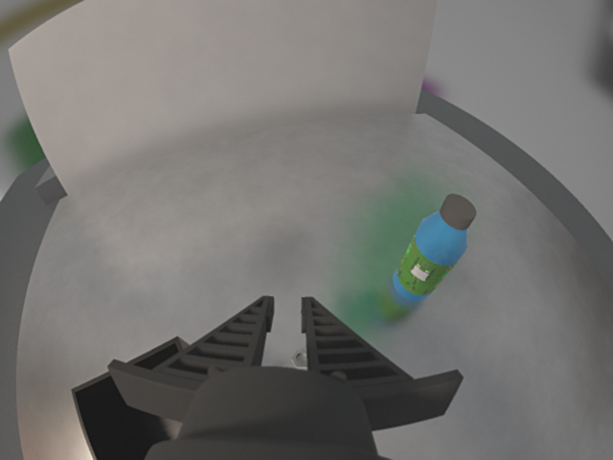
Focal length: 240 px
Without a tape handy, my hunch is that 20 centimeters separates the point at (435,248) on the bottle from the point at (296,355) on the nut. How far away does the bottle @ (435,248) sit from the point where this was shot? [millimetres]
183
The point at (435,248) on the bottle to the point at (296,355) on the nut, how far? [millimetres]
151
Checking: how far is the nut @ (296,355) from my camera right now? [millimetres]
196
